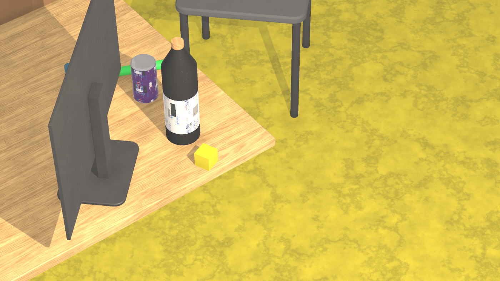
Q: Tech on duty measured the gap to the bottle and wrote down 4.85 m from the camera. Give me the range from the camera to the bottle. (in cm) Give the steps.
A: Distance ≈ 485.0 cm (your figure)
There's nothing to calculate: the depth is 485.0 cm.
